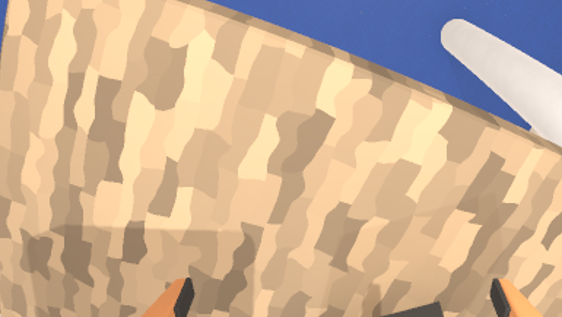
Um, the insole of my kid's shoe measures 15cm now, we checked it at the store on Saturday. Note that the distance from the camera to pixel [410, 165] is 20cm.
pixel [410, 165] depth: 20cm
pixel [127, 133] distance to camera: 20cm
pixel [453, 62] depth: 92cm
